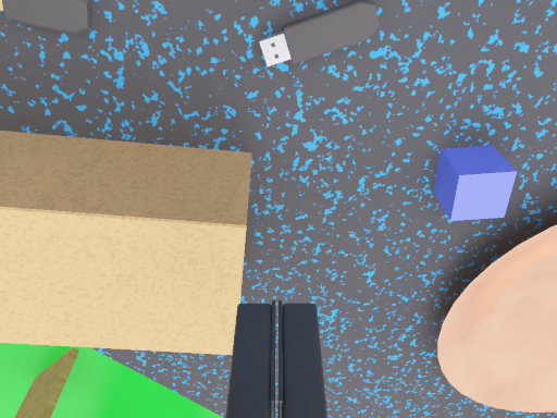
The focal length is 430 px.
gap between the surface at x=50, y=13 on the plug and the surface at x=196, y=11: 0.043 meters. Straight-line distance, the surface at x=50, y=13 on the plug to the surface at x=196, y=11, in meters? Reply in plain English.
You said it's 0.043 meters.
